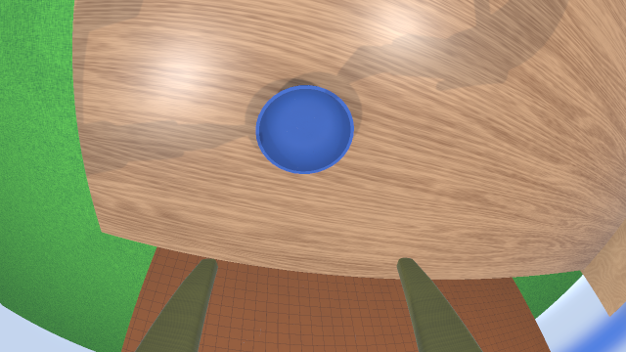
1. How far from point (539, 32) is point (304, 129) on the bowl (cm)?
28.8 cm
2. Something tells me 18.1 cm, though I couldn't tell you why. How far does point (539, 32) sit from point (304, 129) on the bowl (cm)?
28.8 cm
